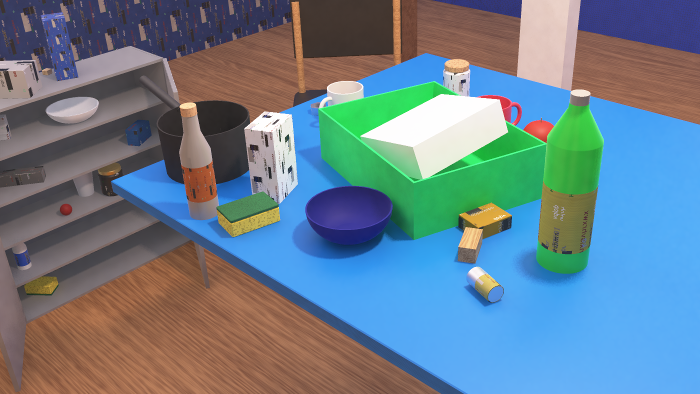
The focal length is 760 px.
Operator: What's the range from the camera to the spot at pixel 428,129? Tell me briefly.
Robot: 4.8 ft.
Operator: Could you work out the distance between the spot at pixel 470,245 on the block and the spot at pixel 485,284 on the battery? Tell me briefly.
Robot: That's roughly 0.4 ft.
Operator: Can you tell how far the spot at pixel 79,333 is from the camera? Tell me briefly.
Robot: Maybe 8.2 ft.
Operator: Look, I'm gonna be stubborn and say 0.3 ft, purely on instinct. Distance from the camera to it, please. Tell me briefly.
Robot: About 8.2 ft.
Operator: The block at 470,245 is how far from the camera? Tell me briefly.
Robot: Around 4.4 ft.
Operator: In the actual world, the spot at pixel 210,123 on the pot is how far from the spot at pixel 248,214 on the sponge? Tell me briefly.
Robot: That's roughly 1.3 ft.
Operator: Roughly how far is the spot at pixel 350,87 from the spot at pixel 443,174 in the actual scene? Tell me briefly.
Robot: Around 1.9 ft.
